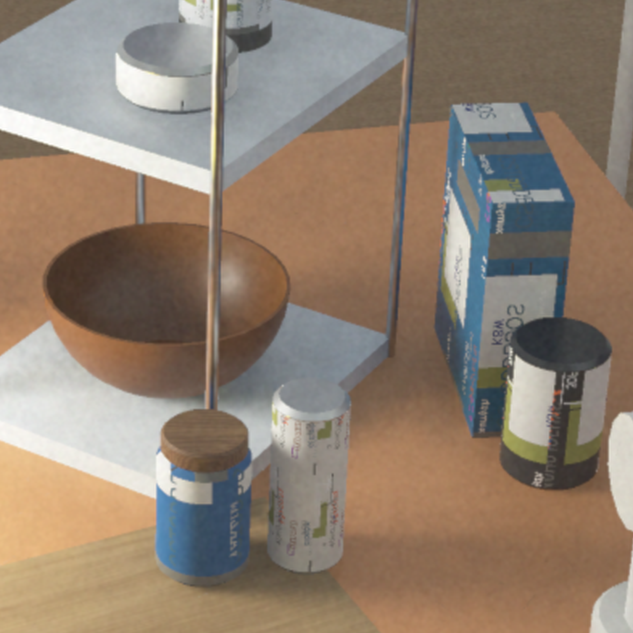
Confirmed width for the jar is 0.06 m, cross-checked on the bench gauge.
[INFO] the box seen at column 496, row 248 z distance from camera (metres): 1.72
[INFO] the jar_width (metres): 0.06
